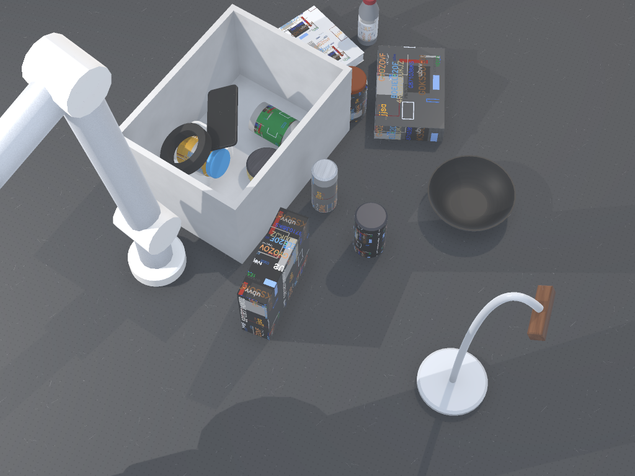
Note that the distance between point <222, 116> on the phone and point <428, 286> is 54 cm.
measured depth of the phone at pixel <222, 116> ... 225 cm.
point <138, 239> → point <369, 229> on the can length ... 45 cm.
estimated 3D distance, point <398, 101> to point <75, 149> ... 71 cm.
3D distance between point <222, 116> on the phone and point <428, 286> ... 54 cm.
